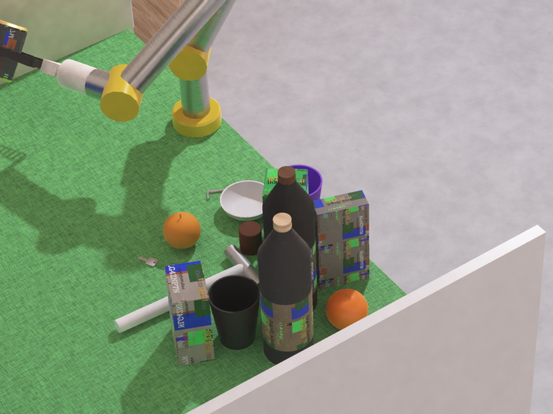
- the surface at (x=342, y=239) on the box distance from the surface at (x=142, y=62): 1.7 ft.
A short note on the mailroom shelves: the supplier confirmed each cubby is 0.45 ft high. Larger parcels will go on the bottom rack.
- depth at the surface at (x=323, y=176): 15.2 ft.
